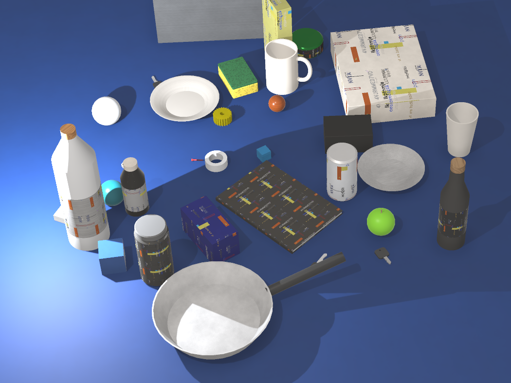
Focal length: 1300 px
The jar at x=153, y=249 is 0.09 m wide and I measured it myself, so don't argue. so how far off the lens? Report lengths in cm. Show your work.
Real size = 9.0 cm (from the question)
Edges: (136, 252), (170, 247)
Apparent size = √((170 - 136)² + (252 - 247)²) = 34 px
Distance from the camera = focal length · real size / apparent size = 1300 · 9.0 / 34 = 344.1 cm
